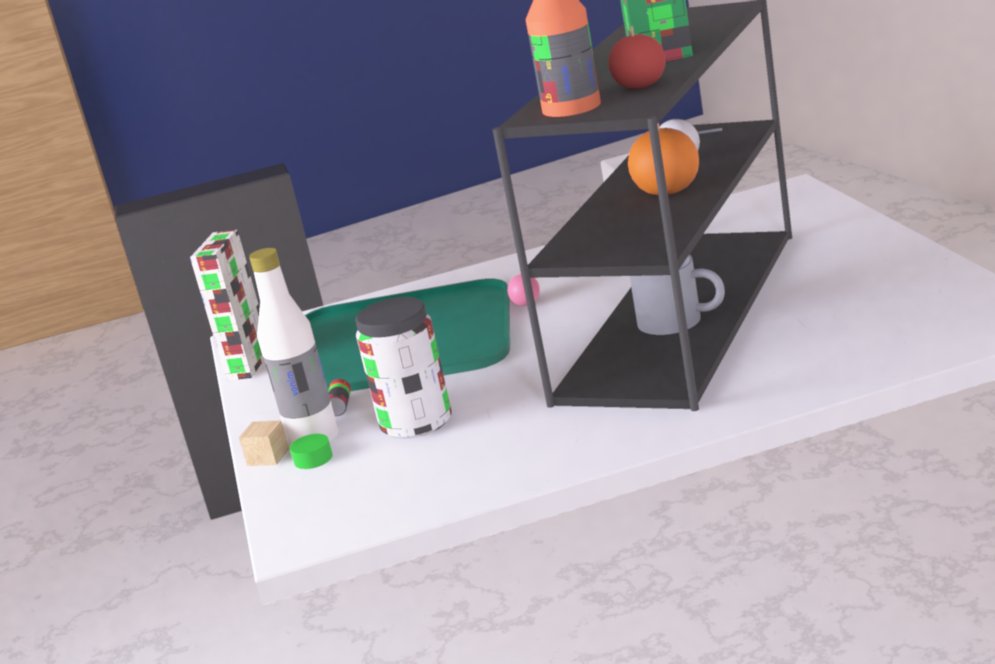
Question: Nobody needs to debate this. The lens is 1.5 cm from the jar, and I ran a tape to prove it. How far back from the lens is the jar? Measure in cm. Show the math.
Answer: 1.5 cm can't be right, so I'll go by the picture.
True span ≈ 15.7 cm
Endpoints: (386, 299), (420, 436)
Span in pixels = √((420 - 386)² + (436 - 299)²) = 141 px
Focal length ≈ 1380 px
Depth = focal length · true span / span in pixels = 1380 · 15.7 / 141 = 153.7 cm
